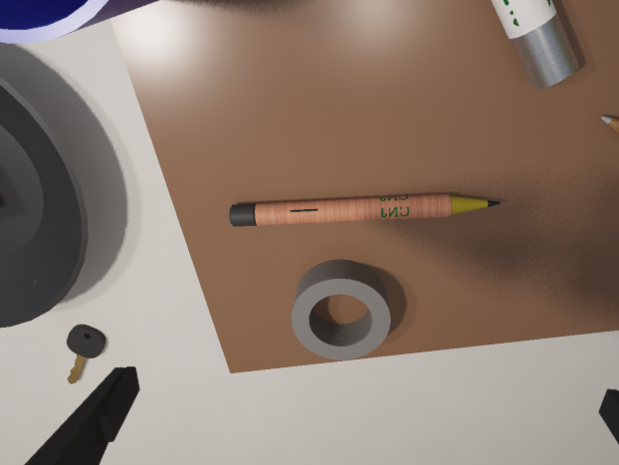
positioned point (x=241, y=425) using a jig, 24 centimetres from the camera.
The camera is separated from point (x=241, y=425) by 24 centimetres.
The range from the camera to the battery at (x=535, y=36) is 14.2 centimetres.
